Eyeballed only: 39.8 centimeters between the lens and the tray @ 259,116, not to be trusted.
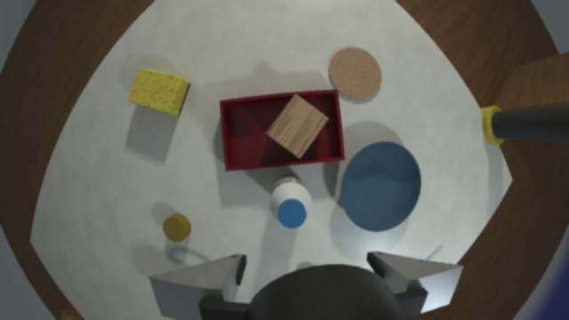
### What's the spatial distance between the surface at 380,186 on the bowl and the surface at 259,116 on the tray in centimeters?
23.6

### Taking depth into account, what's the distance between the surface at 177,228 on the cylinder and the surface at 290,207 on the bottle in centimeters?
23.2

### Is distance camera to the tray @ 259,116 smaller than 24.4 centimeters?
no

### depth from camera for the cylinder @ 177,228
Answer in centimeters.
33.7

